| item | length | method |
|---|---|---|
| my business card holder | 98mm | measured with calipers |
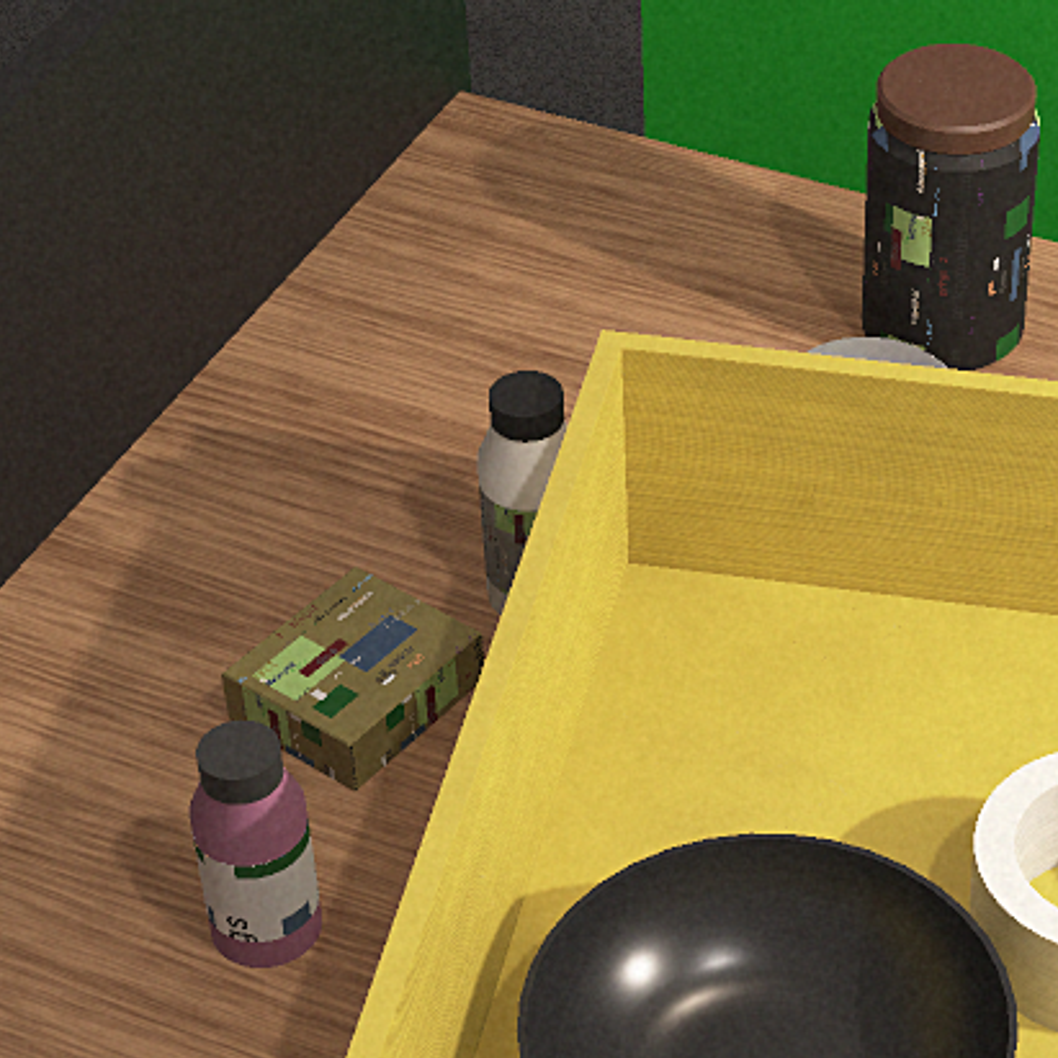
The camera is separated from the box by 1199mm.
